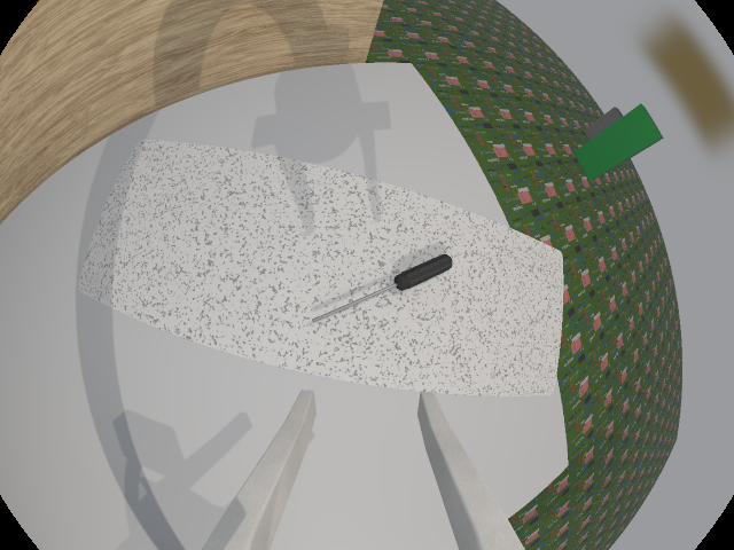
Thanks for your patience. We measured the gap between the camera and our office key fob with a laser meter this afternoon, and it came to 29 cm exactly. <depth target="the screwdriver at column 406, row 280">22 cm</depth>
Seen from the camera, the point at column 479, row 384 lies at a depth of 23 cm.
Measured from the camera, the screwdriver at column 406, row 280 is 22 cm away.
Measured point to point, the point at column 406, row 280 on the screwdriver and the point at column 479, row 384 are 13 cm apart.
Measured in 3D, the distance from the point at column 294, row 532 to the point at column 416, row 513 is 12 cm.
